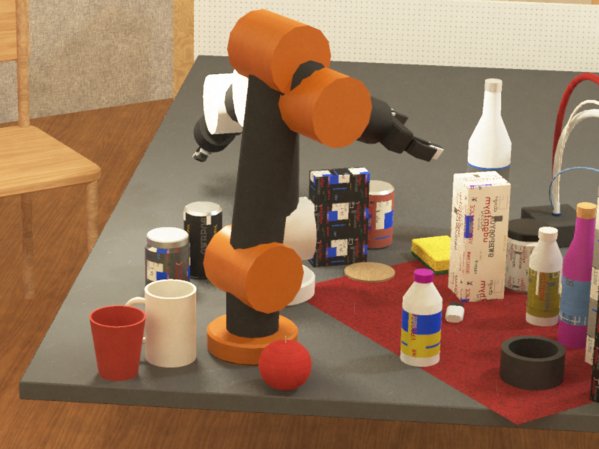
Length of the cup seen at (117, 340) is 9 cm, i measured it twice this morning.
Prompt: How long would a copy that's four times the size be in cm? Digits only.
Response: 36

